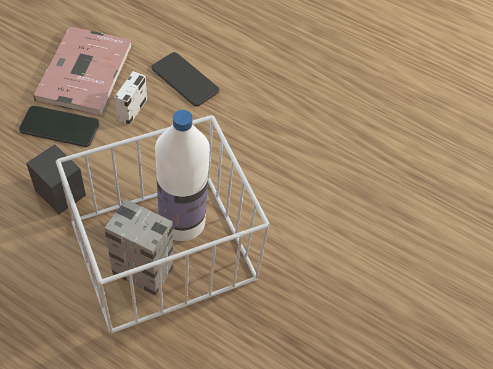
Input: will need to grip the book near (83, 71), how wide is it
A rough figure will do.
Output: around 15 cm
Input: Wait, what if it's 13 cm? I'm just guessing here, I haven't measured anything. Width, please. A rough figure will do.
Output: around 15 cm
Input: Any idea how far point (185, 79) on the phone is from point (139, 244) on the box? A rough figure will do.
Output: around 52 cm
